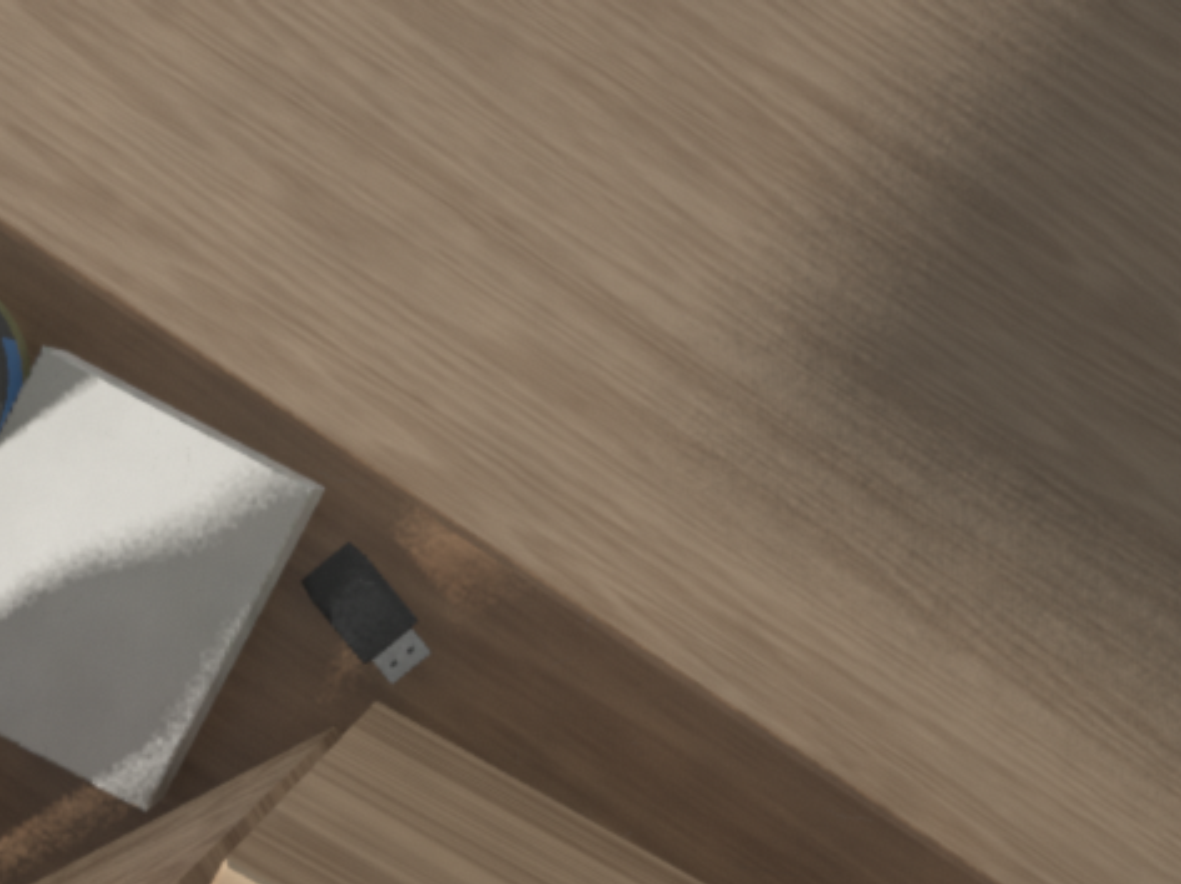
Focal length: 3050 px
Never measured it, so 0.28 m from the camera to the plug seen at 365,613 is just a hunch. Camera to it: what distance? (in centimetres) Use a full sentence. The range from the camera to the plug seen at 365,613 is 85 cm.
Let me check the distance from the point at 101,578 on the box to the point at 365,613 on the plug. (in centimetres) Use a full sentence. Measured point to point, the point at 101,578 on the box and the point at 365,613 on the plug are 7.5 cm apart.
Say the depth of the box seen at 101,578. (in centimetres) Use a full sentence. Seen from the camera, the box seen at 101,578 lies at a depth of 82.3 cm.
